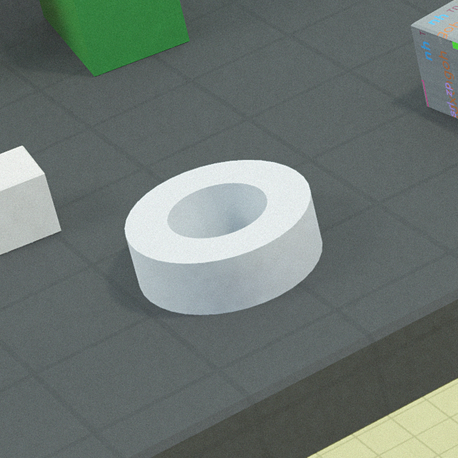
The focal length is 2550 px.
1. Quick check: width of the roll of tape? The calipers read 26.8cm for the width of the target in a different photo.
5.8cm
